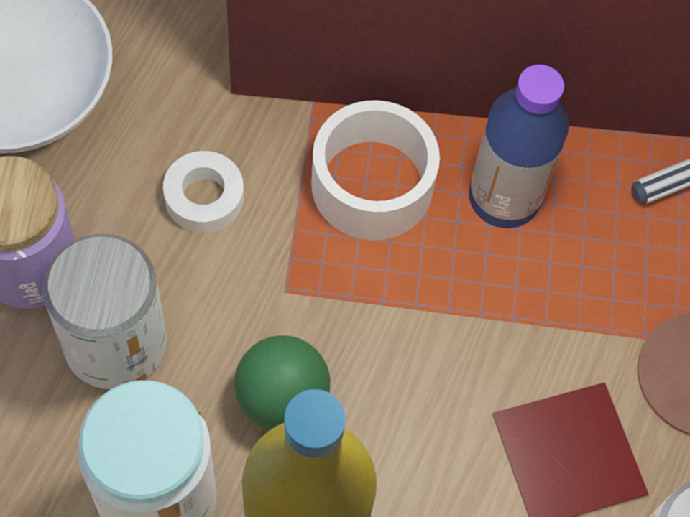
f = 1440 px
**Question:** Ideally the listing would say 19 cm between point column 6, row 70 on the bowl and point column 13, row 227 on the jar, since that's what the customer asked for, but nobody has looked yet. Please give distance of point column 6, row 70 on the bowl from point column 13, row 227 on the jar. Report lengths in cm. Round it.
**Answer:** 22 cm

